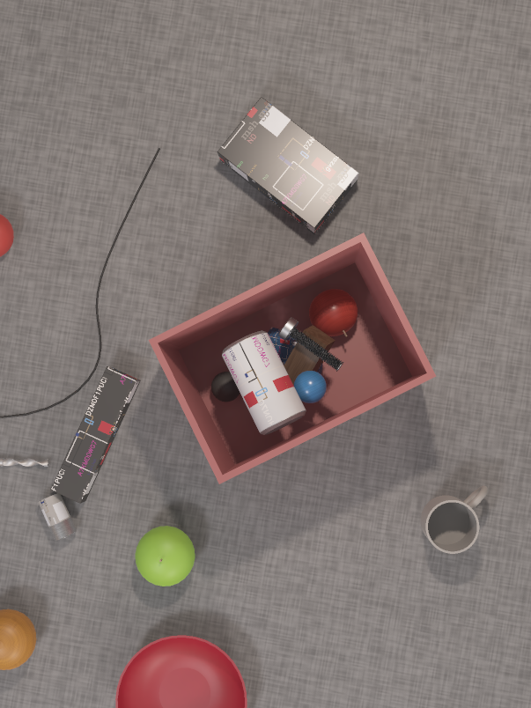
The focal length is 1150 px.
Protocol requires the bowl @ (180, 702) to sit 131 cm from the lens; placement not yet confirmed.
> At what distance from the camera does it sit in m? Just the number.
1.63
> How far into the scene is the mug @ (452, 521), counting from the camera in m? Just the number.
1.62
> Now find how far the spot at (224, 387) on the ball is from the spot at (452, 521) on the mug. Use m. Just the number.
0.37
